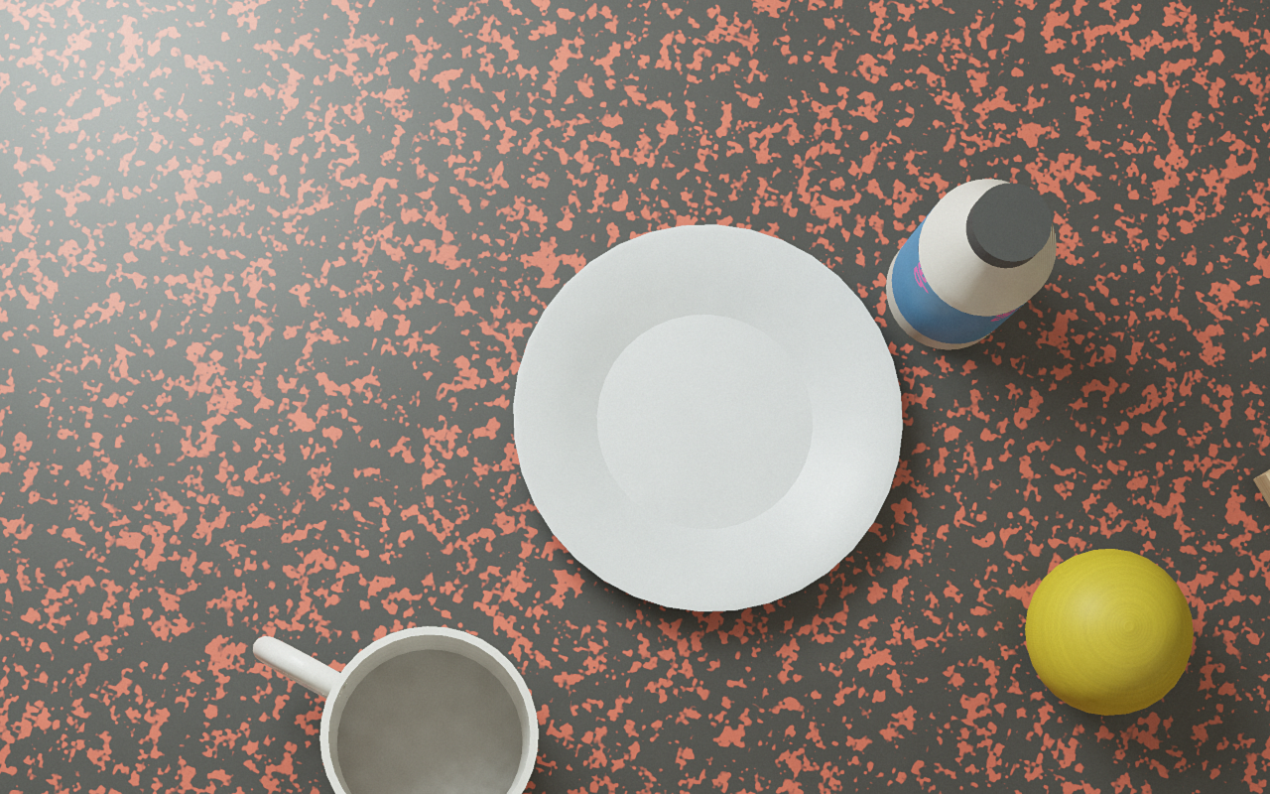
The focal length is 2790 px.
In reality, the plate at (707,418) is 0.158 meters wide.
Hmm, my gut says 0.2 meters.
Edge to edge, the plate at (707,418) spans 0.158 meters.
